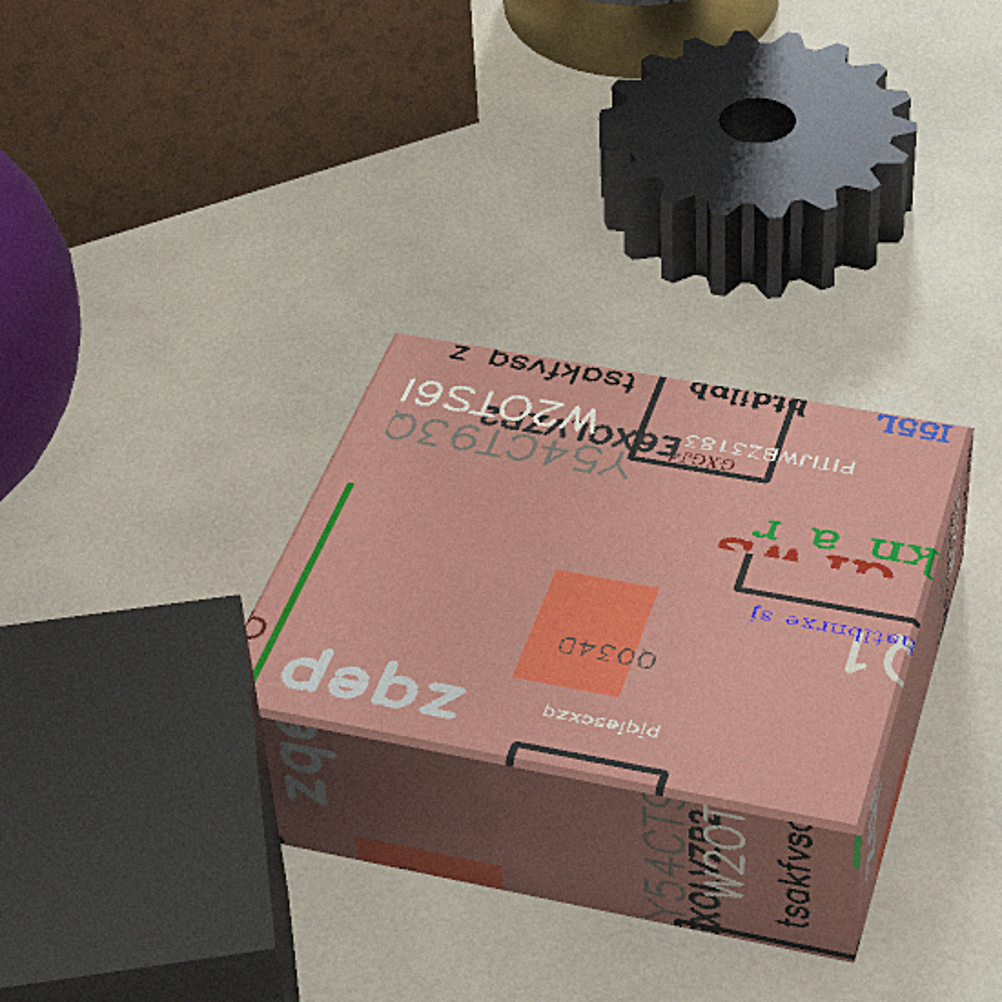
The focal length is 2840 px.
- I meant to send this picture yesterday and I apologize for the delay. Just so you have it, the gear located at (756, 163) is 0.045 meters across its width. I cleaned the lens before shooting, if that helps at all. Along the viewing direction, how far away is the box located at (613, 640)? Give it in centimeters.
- About 32.7 centimetres.
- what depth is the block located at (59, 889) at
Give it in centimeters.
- About 26.9 centimetres.
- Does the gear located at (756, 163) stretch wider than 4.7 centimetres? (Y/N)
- N.
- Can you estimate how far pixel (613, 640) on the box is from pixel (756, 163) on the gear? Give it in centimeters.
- About 10.6 centimetres.
